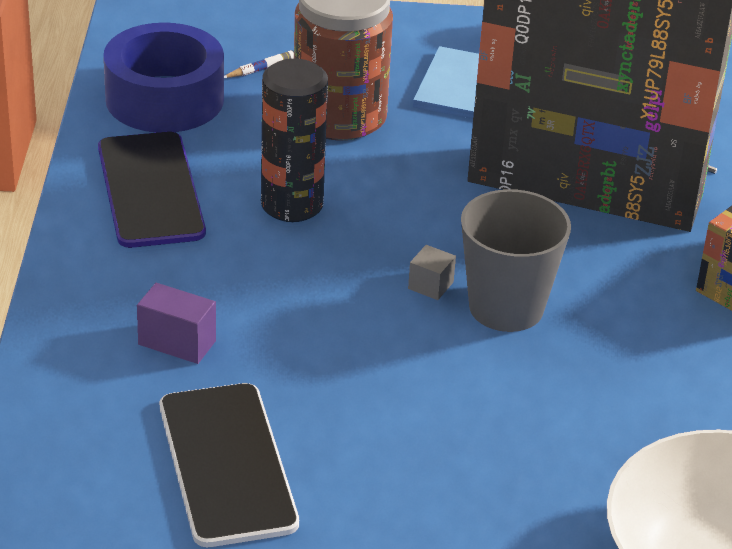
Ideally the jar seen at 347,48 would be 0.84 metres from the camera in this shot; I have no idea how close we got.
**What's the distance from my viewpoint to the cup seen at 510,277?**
1.54 metres

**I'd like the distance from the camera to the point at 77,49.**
3.33 metres

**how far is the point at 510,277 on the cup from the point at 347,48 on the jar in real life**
0.29 metres

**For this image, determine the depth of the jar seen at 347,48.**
1.72 metres

